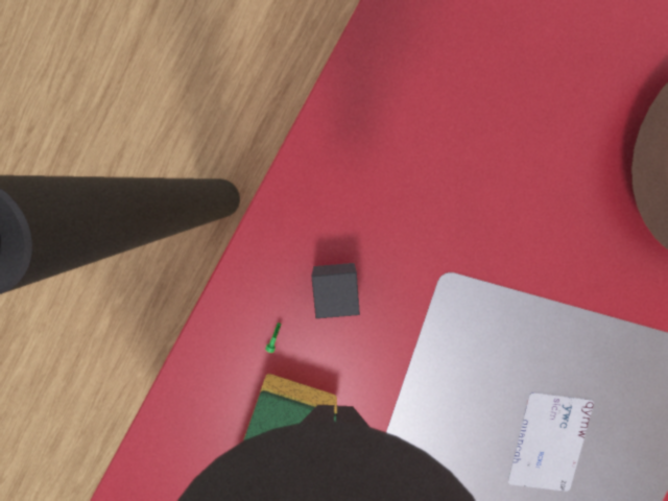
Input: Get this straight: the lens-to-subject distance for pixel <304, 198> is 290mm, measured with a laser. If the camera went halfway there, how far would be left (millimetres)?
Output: 145 mm
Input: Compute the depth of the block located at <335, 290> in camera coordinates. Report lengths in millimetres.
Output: 270 mm
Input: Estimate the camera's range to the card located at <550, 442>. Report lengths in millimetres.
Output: 324 mm
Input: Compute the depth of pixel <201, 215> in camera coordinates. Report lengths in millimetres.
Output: 646 mm
